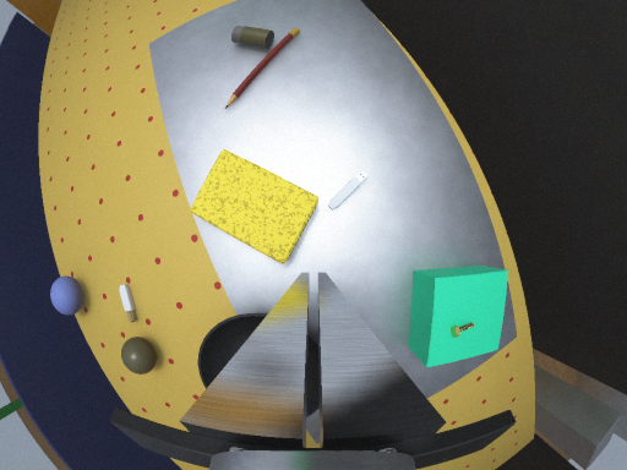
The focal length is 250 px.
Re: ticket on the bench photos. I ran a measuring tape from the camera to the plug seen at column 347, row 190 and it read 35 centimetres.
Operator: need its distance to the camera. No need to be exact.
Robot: Based on your figure, 35 centimetres.
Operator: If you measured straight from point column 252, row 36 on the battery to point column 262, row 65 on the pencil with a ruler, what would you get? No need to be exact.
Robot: Straight line: 6 centimetres.
